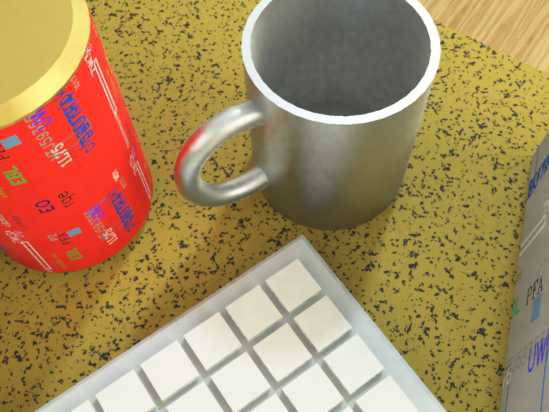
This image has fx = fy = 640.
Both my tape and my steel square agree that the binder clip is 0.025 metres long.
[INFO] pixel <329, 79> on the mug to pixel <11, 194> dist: 0.15 metres
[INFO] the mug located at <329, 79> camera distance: 0.293 metres
